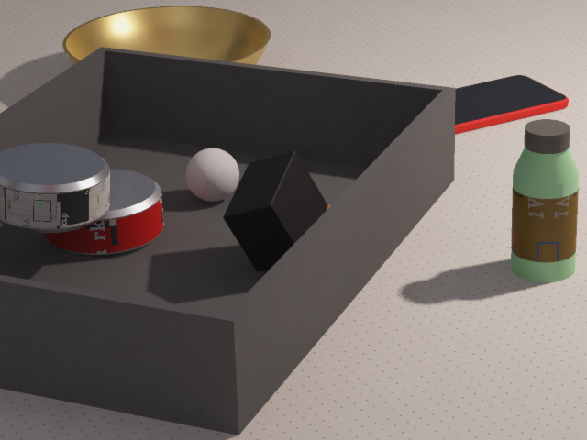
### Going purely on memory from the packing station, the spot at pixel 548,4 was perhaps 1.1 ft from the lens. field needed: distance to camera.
Approximately 5.9 ft.

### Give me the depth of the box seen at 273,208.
4 ft or so.

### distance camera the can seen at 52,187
Its depth is about 4 ft.

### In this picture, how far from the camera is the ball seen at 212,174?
It's roughly 4.4 ft from the lens.

